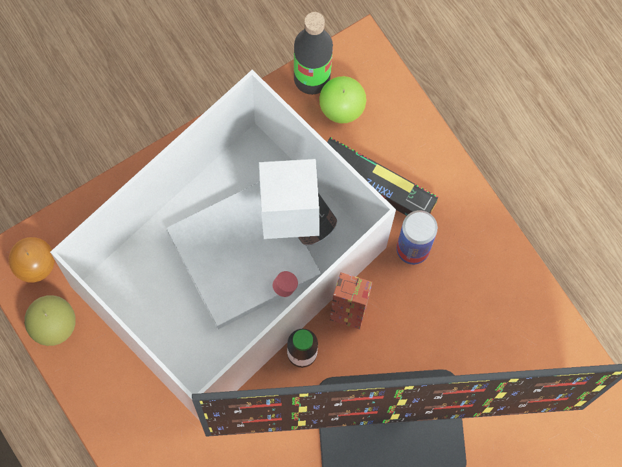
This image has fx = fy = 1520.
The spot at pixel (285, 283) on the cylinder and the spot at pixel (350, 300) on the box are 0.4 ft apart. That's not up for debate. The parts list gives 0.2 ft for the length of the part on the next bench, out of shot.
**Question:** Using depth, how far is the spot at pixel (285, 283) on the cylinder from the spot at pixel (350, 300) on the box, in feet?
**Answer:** 0.4 ft

